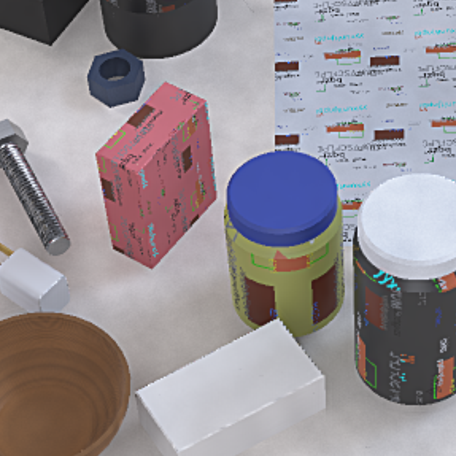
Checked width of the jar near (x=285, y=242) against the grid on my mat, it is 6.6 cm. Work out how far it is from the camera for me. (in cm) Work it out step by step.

True size ≈ 6.6 cm (as stated)
Endpoints: (228, 245), (342, 242)
Size in pixels = √((342 − 228)² + (245 − 242)²) = 114 px
Focal length ≈ 1790 px
Distance = focal length × true size ÷ size in pixels = 1790 × 6.6 ÷ 114 = 103.6 cm
